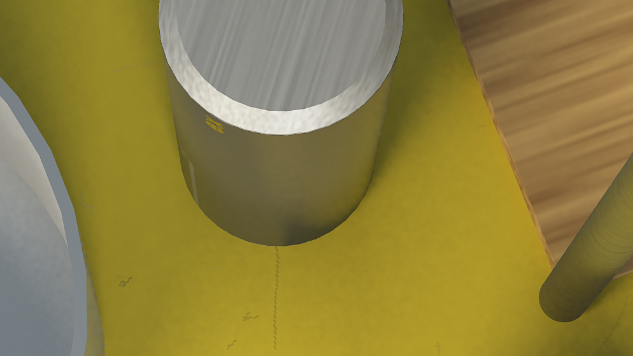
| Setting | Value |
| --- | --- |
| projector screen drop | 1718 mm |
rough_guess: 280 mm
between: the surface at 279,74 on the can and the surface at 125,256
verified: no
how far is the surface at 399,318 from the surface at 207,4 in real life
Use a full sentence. The surface at 207,4 and the surface at 399,318 are 150 mm apart.
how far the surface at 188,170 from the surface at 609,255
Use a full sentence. The Euclidean distance from the surface at 188,170 to the surface at 609,255 measures 119 mm.
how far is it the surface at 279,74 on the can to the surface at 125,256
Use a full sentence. Measured in 3D, the distance from the surface at 279,74 on the can to the surface at 125,256 is 141 mm.
